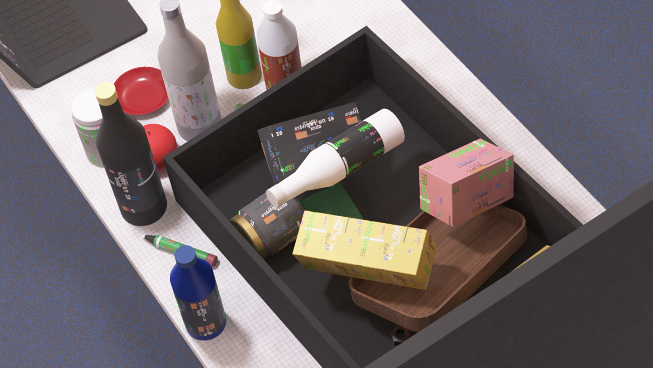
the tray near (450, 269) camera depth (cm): 203
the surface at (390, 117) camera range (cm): 209
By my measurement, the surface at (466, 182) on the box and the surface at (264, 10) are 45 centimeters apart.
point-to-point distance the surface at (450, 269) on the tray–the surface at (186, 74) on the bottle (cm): 52
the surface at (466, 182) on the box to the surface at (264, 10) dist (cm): 45
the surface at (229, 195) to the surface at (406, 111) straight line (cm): 34
